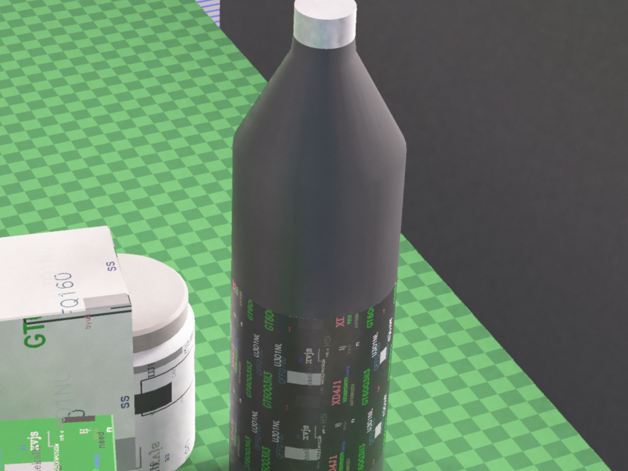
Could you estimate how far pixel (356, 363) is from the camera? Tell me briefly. Along the camera's viewing axis, pixel (356, 363) is 0.977 m out.
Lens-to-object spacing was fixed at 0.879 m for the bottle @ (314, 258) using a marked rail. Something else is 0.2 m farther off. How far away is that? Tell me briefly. It works out to 1.079 m.
